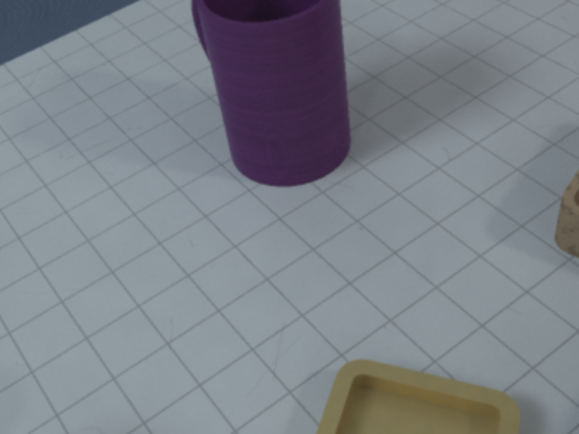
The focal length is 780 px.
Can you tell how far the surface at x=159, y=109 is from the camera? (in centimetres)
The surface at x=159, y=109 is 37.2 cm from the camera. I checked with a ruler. 37.2 cm.
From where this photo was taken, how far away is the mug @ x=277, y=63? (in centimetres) Roughly 28.1 cm.
